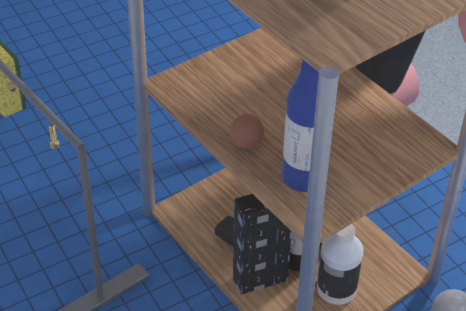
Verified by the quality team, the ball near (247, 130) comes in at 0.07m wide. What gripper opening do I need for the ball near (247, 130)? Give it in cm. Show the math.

Real size ≈ 7.0 cm (your figure)
So the width is 7.0 cm.
